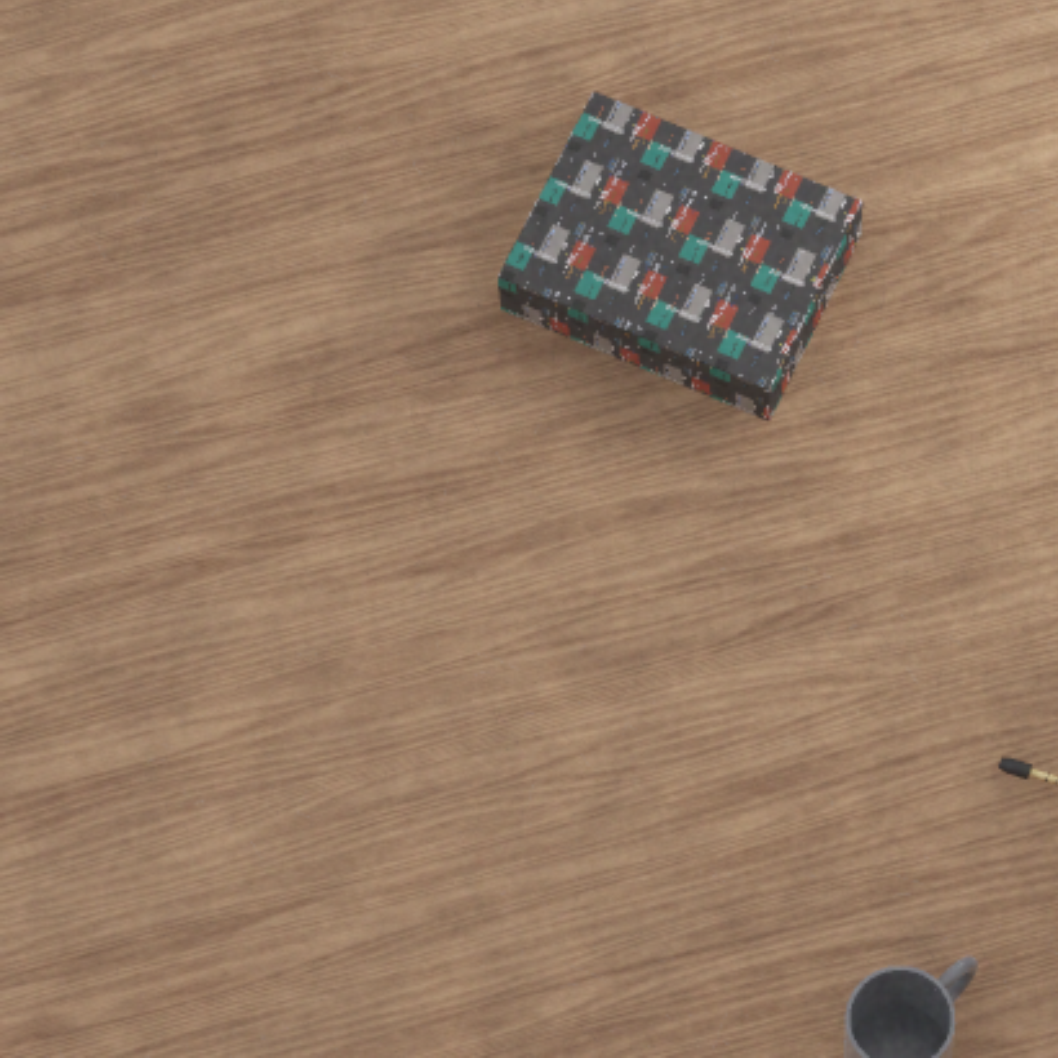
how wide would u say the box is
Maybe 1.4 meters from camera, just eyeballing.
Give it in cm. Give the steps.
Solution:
Depth ≈ 391.1 cm
Opposite edges: (540, 196), (821, 313)
Apparent span = √((821 - 540)² + (313 - 196)²) = 304 px
Focal length ≈ 5500 px
Physical span = depth · apparent span / focal length = 391.1 · 304 / 5500 = 21.6 cm
